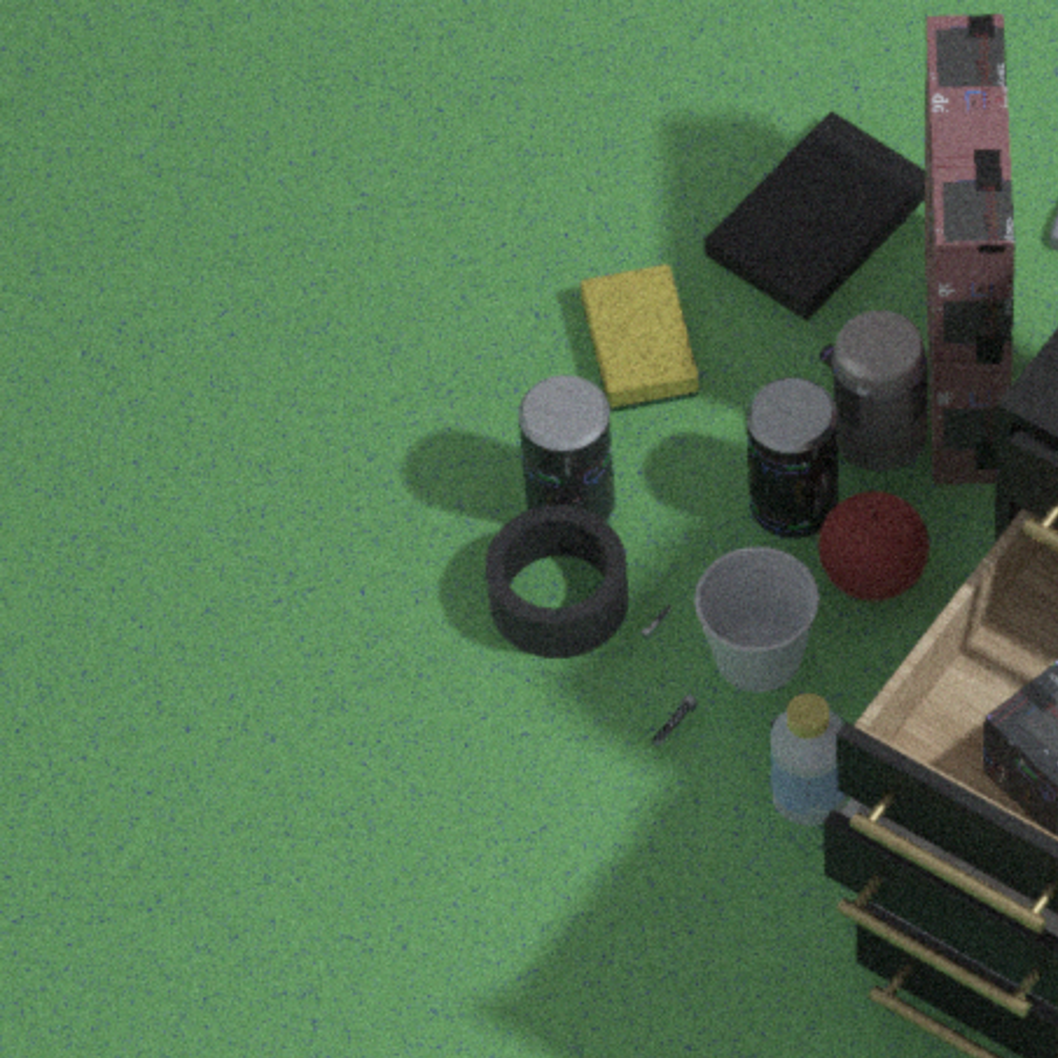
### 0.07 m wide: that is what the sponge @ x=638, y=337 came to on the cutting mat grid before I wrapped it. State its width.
It's 0.07 m, as stated.

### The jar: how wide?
0.07 m

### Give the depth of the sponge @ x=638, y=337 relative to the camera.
That's 4.82 m.

